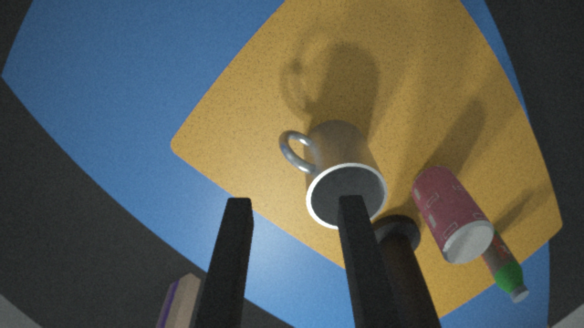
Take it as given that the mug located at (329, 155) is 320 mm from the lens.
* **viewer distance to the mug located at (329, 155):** 320 mm
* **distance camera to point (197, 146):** 422 mm
